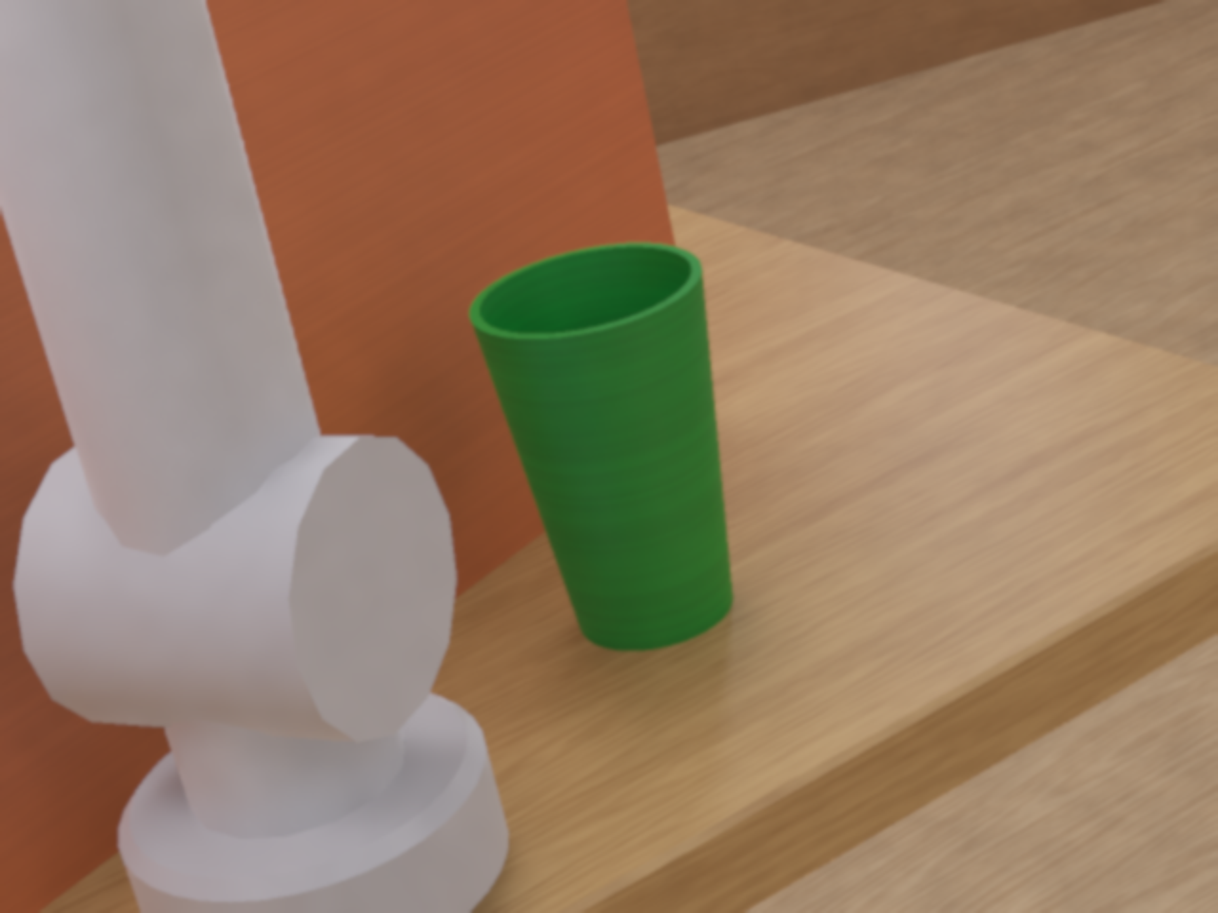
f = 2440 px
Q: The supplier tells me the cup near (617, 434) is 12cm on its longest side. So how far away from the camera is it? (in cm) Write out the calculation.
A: Physical size: about 12.0 cm (given)
Edges: (581, 249), (619, 648)
Size in the image = sqrt((619 - 581)^2 + (648 - 249)^2) = 401 px
Depth = focal length * physical size / size in the image = 2440 * 12.0 / 401 = 73.0 cm
